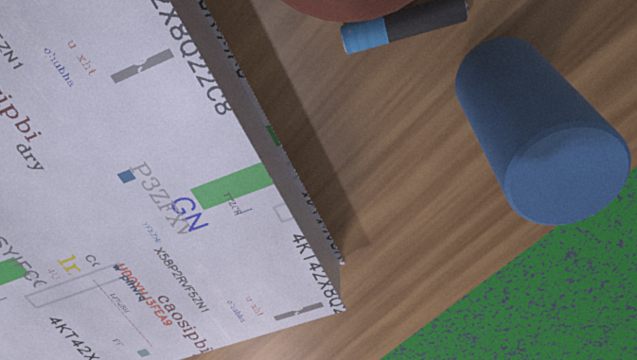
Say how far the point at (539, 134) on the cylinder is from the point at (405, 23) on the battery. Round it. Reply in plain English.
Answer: The segment joining the point at (539, 134) on the cylinder and the point at (405, 23) on the battery has a length of 7 centimetres.
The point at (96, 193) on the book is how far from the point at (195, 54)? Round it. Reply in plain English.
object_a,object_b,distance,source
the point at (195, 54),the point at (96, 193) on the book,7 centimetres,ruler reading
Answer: A straight line from the point at (96, 193) on the book to the point at (195, 54) would be 7 centimetres long.
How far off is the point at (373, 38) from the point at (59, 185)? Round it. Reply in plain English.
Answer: The segment joining the point at (59, 185) and the point at (373, 38) has a length of 13 centimetres.
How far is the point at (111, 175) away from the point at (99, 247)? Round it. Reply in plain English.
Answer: Between the point at (111, 175) and the point at (99, 247), the distance is 4 centimetres.
